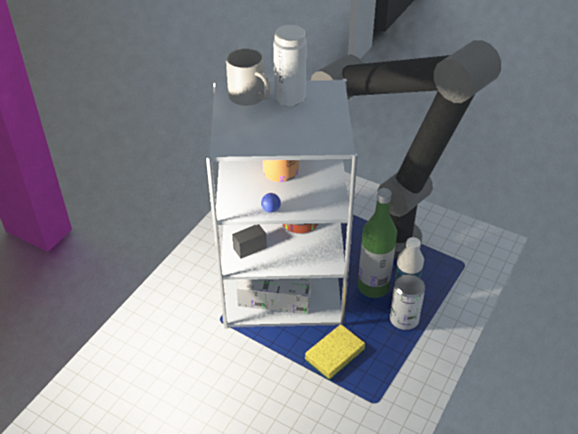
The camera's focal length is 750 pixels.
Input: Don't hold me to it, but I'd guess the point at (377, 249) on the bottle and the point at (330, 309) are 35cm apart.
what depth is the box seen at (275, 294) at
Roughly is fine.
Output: 169cm
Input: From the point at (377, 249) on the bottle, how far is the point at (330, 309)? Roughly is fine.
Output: 19cm
